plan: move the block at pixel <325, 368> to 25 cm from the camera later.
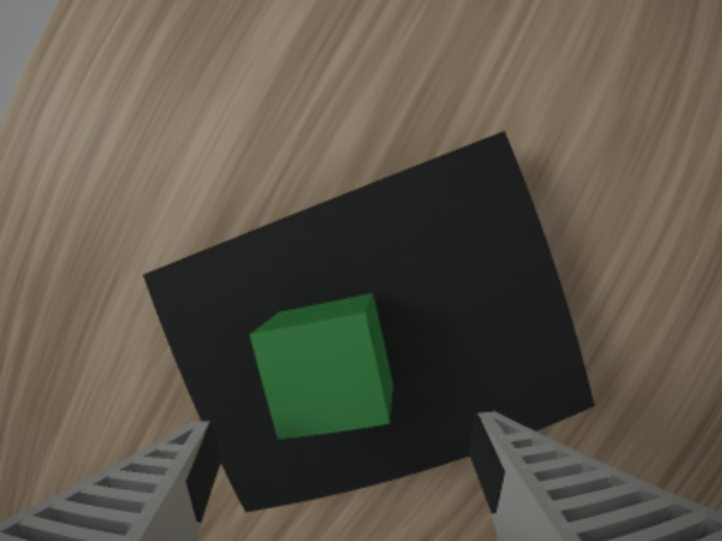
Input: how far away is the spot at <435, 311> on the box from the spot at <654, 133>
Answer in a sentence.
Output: The 3D distance between the spot at <435, 311> on the box and the spot at <654, 133> comes to 12 cm.
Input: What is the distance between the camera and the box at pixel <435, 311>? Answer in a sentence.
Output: The camera sees the box at pixel <435, 311> at a depth of 15 cm.
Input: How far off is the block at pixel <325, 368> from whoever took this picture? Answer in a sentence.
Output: The block at pixel <325, 368> has a depth from the camera of 13 cm.
